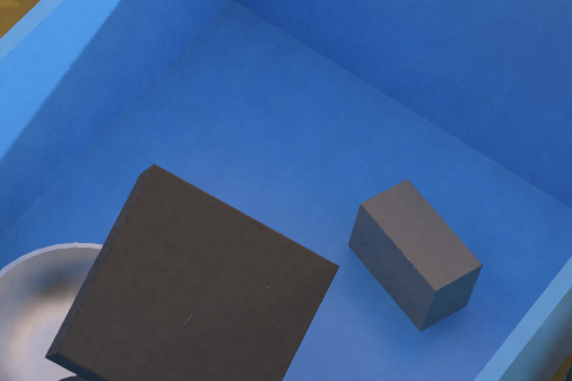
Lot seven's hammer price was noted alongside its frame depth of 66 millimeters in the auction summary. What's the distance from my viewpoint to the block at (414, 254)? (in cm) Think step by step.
True size ≈ 7.8 cm
Endpoints: (369, 200), (459, 308)
Apparent size = √((459 − 369)² + (308 − 200)²) = 141 px
Focal length ≈ 2160 px
Depth = focal length × true size ÷ apparent size = 2160 × 7.8 ÷ 141 = 119.5 cm
